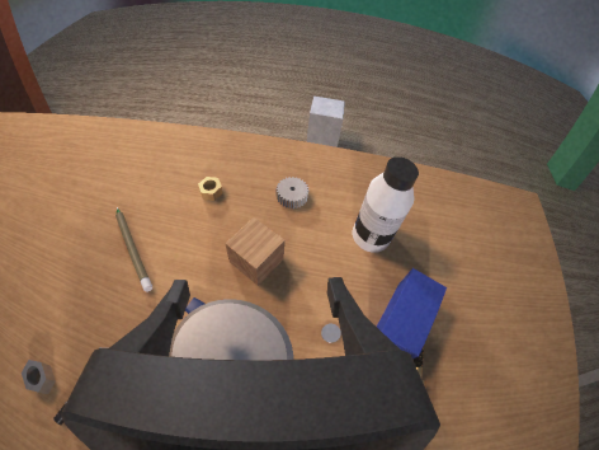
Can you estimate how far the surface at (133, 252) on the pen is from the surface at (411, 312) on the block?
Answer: 0.284 m
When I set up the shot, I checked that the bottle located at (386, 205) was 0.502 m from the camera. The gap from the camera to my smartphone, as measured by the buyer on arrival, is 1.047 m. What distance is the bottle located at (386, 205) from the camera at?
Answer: 0.502 m
